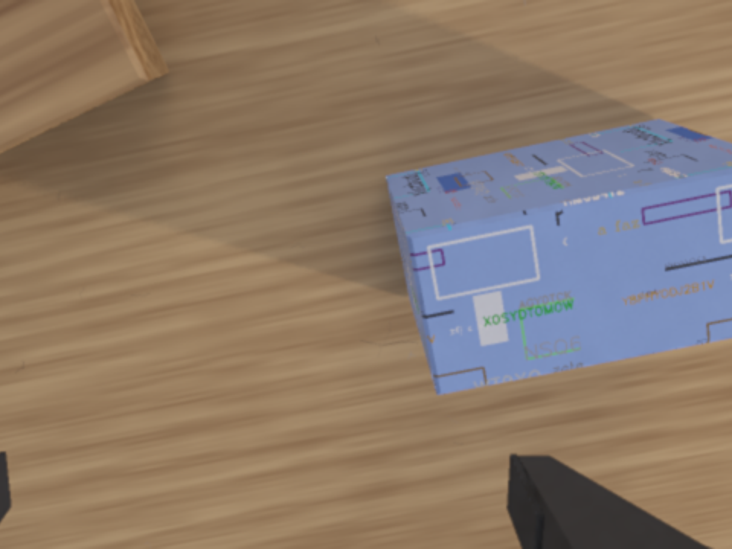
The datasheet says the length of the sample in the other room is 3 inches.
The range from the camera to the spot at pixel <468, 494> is 9 inches.
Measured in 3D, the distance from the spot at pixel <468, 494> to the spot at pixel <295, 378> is 2 inches.
